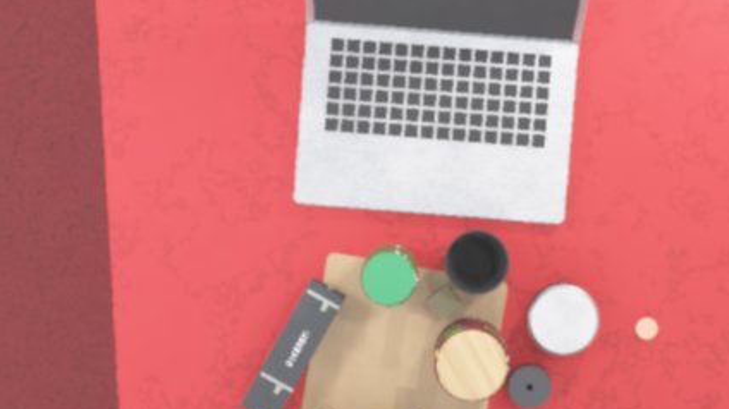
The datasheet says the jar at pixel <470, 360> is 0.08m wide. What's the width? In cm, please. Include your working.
Physical size = 8.0 cm (from the question)
No estimate is needed, so the answer is 8.0 cm.
